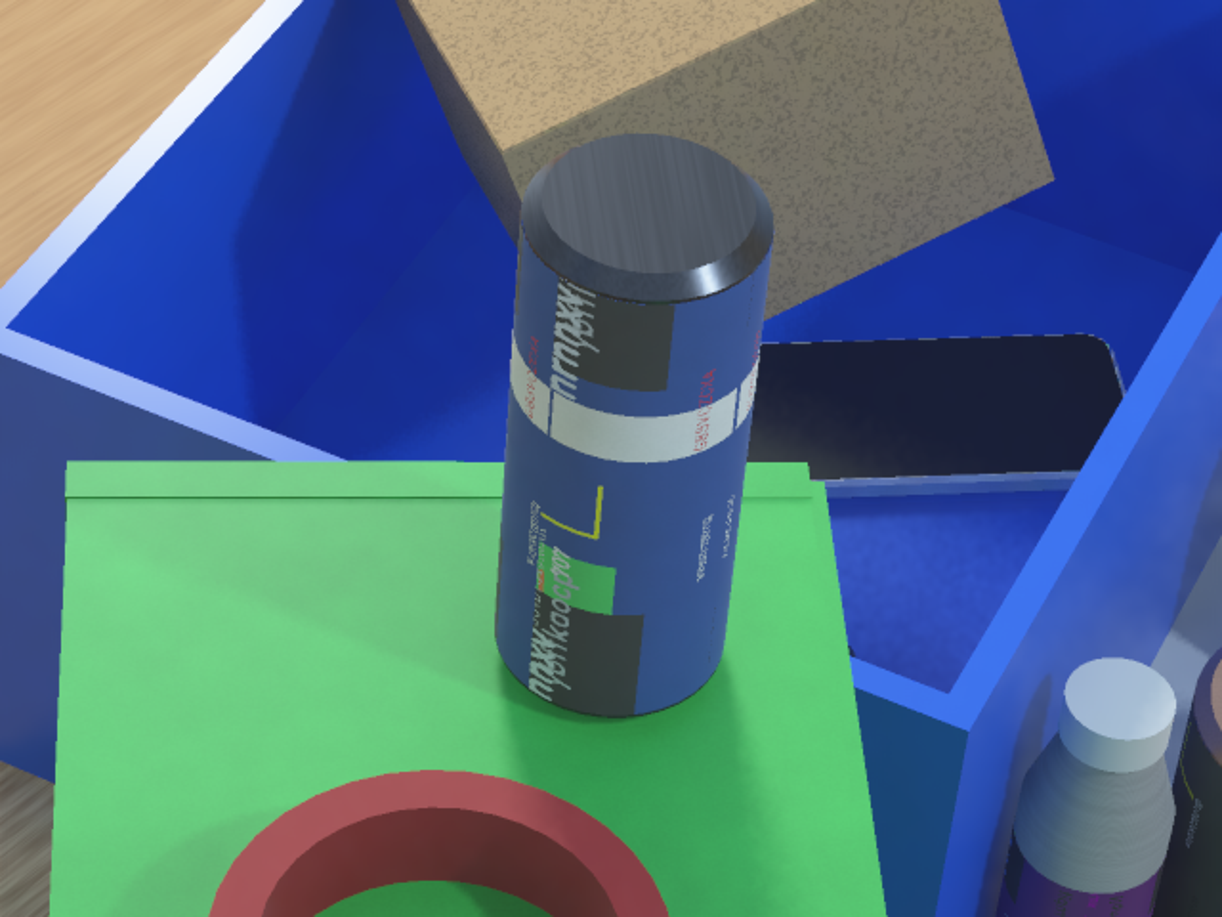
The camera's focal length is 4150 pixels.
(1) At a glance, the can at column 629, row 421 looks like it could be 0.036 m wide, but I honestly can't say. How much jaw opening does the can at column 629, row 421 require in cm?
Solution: 5.2
